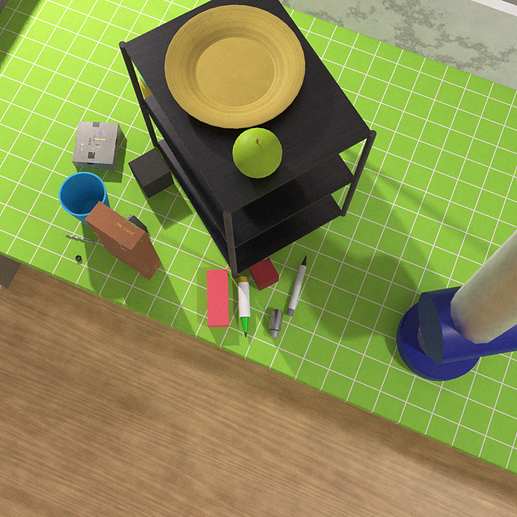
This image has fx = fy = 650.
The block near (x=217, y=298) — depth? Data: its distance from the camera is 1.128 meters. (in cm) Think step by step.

Distance = 112.8 cm (from the question)
Answer: 112.8 cm
